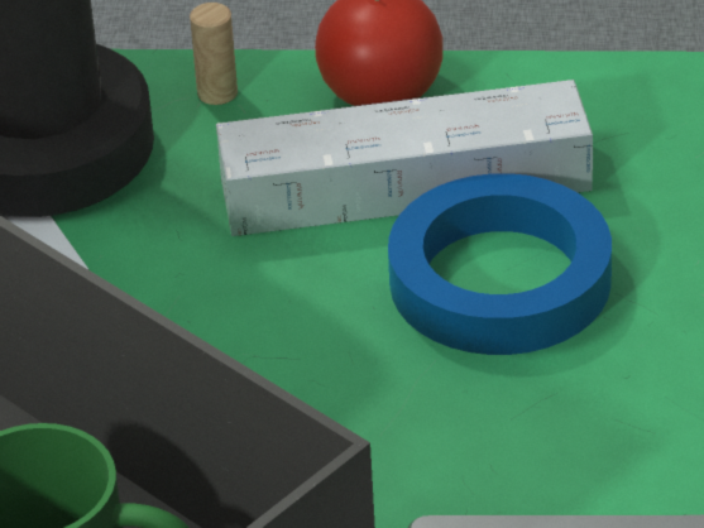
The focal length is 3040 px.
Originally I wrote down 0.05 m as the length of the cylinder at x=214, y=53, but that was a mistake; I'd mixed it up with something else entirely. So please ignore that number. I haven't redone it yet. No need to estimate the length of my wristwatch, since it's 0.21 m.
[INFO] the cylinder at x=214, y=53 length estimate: 0.06 m
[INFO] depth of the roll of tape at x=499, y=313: 1.46 m
